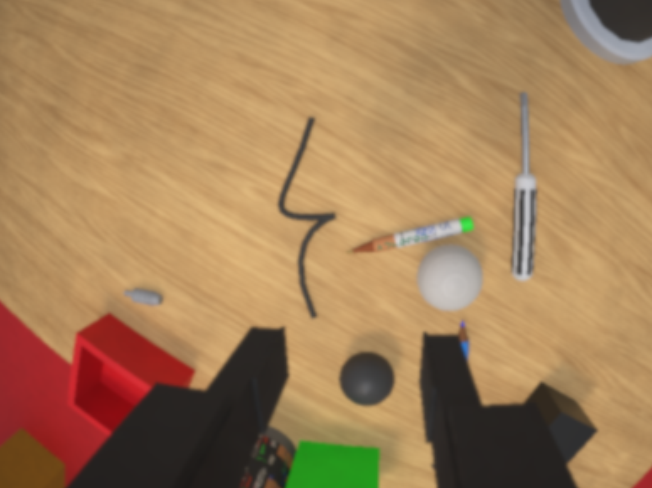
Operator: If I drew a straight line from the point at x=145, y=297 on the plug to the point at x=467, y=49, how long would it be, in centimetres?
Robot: approx. 29.8 cm
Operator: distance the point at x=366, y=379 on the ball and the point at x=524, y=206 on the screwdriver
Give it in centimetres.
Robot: approx. 15.5 cm
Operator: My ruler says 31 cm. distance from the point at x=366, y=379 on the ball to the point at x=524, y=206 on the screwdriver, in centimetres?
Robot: 31 cm
